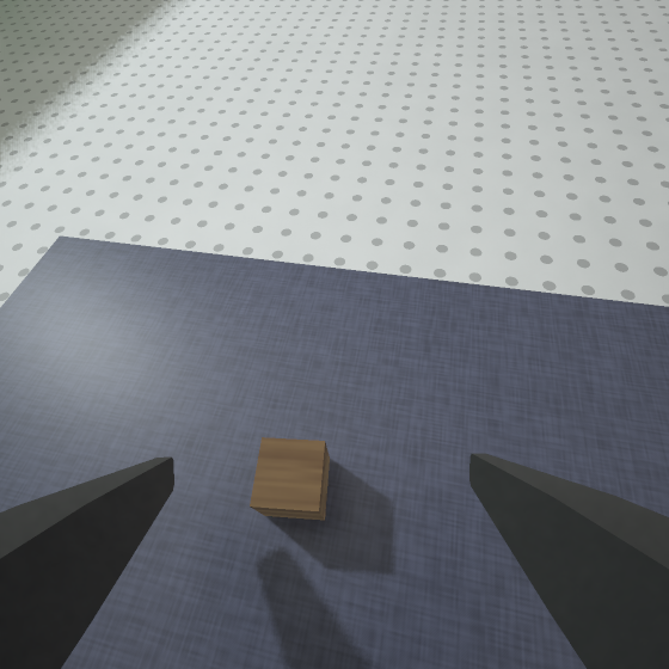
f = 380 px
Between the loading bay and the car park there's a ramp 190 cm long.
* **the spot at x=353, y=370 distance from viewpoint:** 16.9 cm
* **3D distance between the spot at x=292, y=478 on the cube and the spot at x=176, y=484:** 5.4 cm
